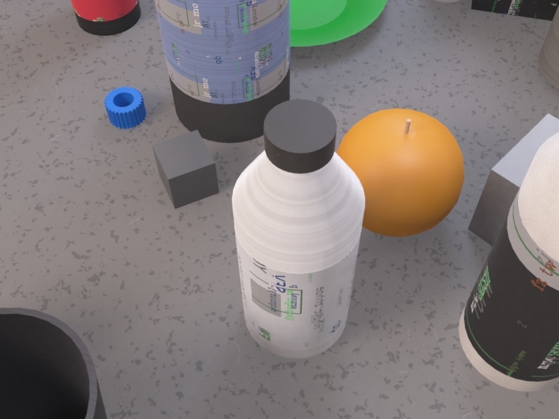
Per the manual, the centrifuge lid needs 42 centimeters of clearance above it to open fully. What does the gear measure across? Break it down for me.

Distance ~ 48.8 cm
Opposite edges: (107, 113), (143, 102)
Apparent span = sqrt((143 - 107)**2 + (113 - 102)**2) = 38 px
Focal length ~ 670 px
Real span = distance * apparent span / focal length = 48.8 * 38 / 670 = 2.8 cm
